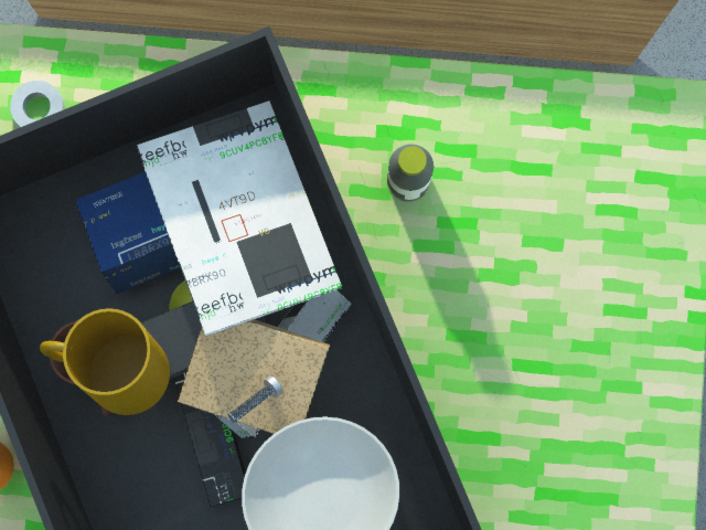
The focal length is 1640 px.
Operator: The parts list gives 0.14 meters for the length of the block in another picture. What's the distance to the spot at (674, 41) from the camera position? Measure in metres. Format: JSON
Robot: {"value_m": 2.68}
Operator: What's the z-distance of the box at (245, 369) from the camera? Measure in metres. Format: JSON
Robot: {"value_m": 1.72}
